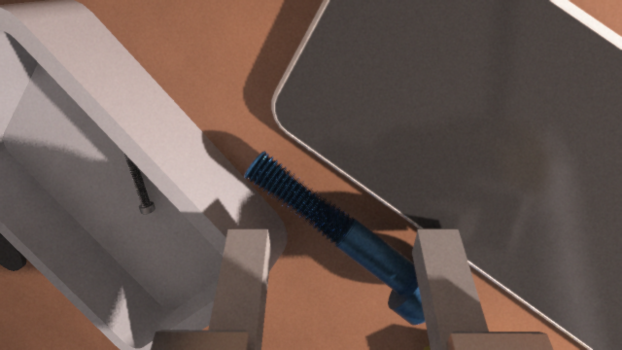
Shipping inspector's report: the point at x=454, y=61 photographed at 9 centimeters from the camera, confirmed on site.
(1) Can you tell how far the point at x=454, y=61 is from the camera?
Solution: 9 centimeters.
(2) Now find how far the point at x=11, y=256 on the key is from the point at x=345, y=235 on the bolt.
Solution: 16.9 centimeters.
